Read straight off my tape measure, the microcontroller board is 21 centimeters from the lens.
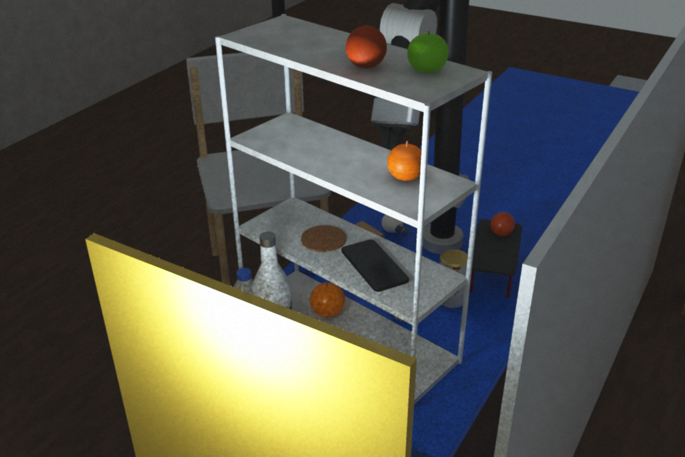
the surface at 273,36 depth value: 137.2 centimeters
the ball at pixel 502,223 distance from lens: 176.7 centimeters
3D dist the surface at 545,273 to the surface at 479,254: 63.7 centimeters
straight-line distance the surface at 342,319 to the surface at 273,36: 62.9 centimeters
